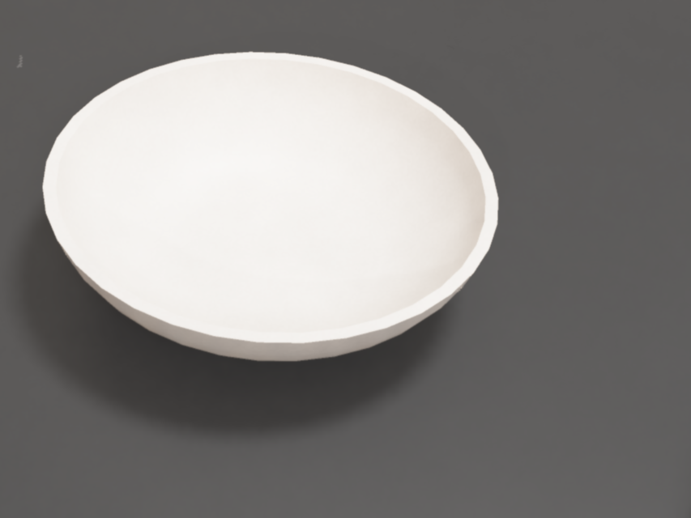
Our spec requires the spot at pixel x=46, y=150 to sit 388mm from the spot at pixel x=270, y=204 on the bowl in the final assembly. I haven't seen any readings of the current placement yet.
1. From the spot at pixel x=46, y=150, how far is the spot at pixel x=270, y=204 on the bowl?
approx. 66mm
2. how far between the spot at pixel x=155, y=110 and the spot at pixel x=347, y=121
approx. 52mm
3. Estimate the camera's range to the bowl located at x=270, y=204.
approx. 362mm
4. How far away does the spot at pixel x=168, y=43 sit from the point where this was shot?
approx. 420mm
